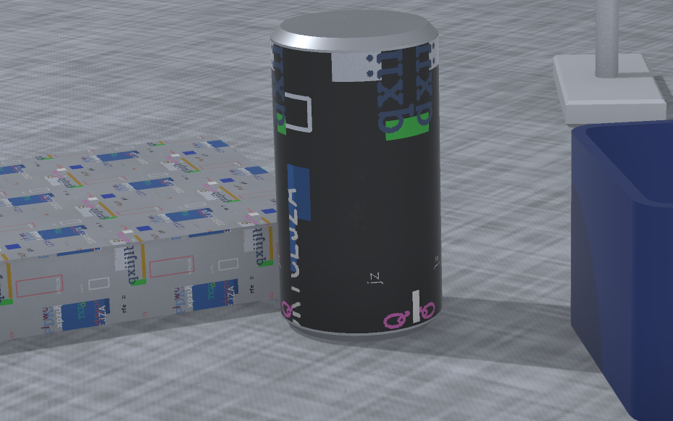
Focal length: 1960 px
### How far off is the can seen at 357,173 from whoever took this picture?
Roughly 75cm

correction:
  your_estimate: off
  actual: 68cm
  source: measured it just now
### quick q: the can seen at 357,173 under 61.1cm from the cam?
No

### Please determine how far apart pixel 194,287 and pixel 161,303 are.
Roughly 1.4cm

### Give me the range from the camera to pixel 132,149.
Roughly 85.7cm

